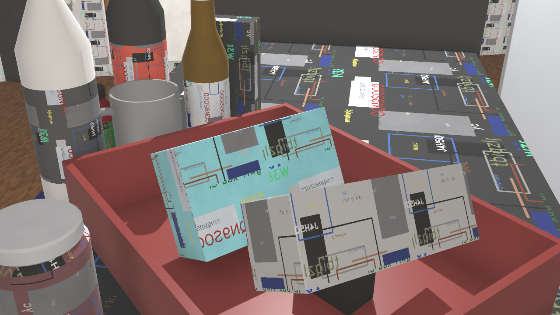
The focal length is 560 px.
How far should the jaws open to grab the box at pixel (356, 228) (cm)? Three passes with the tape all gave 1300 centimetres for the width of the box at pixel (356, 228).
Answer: It looks closer to 6.7 centimetres, so I'd double-check that 1300 centimetres.
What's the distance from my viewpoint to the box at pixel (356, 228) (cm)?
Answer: 40.8 centimetres
